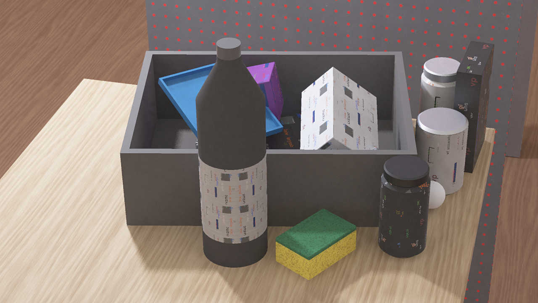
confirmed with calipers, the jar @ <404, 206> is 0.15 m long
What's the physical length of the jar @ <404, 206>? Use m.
0.15 m
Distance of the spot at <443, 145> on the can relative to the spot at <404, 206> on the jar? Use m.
0.18 m
